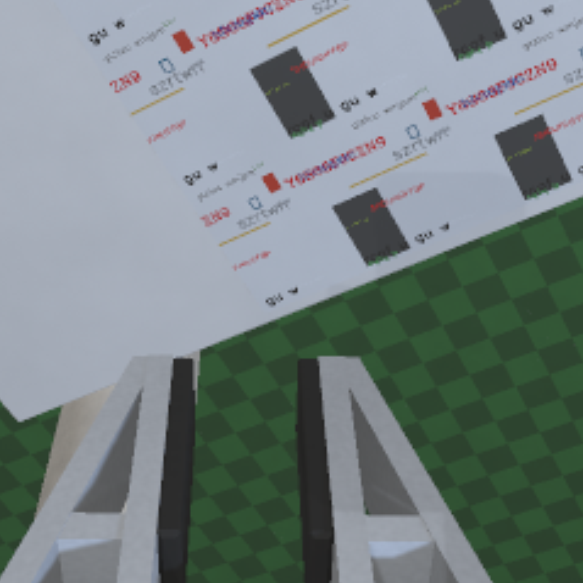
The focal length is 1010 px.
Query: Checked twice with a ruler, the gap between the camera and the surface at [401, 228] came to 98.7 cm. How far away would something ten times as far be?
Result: That would be 987 cm.
